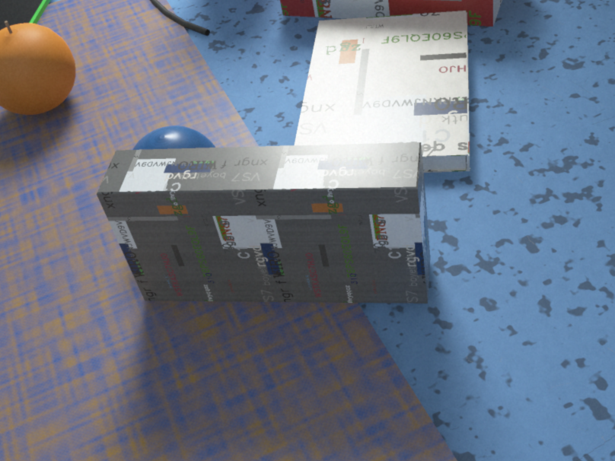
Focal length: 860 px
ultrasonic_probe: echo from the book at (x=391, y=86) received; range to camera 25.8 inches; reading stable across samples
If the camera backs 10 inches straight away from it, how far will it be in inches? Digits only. 35.8
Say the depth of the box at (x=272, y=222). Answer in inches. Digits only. 19.1
